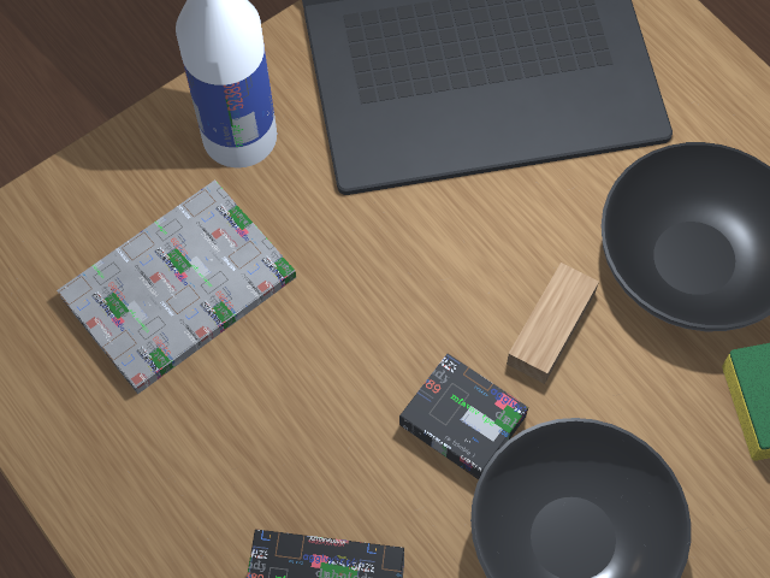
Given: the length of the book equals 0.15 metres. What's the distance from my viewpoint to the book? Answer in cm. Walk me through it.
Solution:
True size ≈ 15.0 cm, as given
Endpoints: (97, 342), (255, 225)
Size in the image = √((255 - 97)² + (342 - 225)²) = 197 px
Focal length ≈ 1370 px
Depth = focal length · true size / size in the image = 1370 · 15.0 / 197 = 104.3 cm
